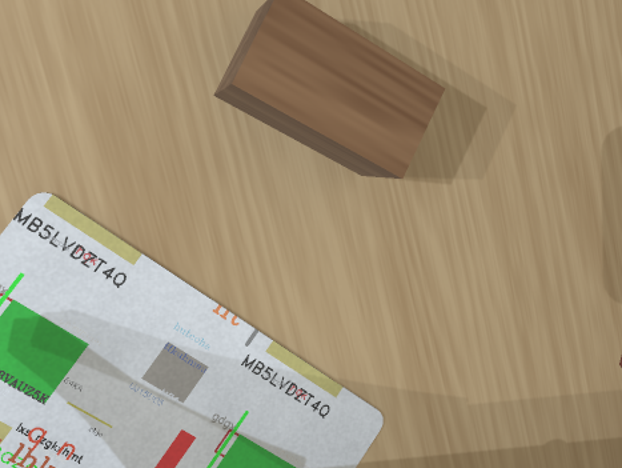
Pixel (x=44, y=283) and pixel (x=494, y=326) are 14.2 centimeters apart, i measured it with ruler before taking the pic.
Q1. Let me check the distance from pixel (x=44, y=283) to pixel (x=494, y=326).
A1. 14.2 centimeters

